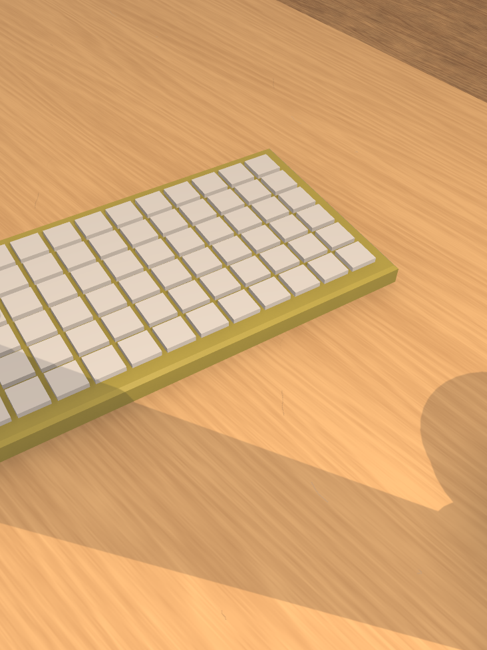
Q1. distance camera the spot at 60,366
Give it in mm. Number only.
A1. 361

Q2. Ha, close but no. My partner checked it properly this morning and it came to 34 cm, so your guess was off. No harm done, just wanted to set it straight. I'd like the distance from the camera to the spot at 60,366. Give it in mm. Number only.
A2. 340

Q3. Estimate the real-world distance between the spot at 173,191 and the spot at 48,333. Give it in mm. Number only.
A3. 119

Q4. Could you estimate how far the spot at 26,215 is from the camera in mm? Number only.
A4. 433

